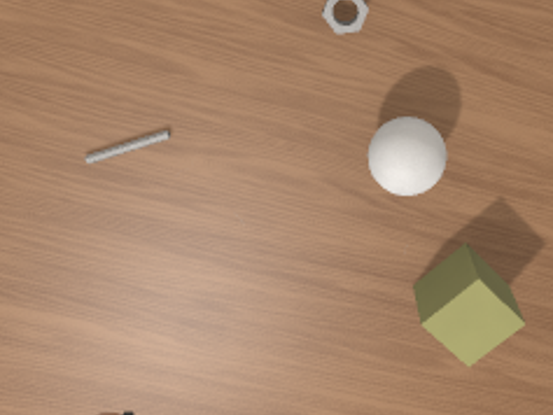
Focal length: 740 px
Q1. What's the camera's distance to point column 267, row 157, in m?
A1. 0.399 metres

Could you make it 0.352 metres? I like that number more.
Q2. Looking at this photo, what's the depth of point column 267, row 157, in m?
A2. 0.399 metres

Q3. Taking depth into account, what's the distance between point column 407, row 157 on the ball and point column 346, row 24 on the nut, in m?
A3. 0.07 metres

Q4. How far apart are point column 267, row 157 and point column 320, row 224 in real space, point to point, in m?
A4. 0.049 metres

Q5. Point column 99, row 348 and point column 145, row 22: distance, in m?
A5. 0.198 metres

